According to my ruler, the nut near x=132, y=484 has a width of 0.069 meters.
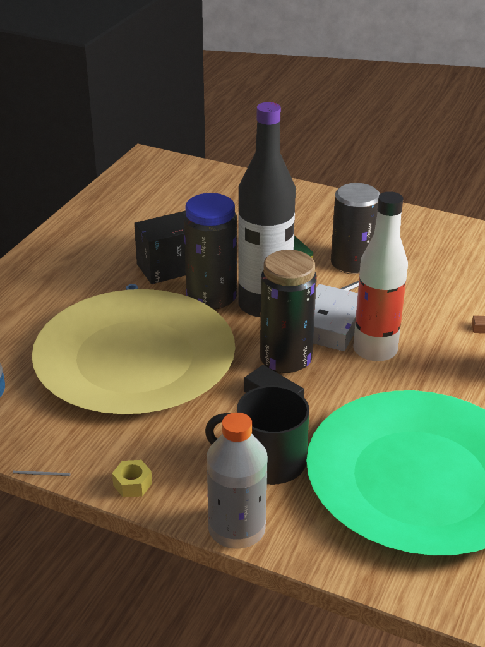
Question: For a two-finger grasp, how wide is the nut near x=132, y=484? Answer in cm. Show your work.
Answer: True span ≈ 6.9 cm (your figure)
There's nothing to calculate: the width is 6.9 cm.
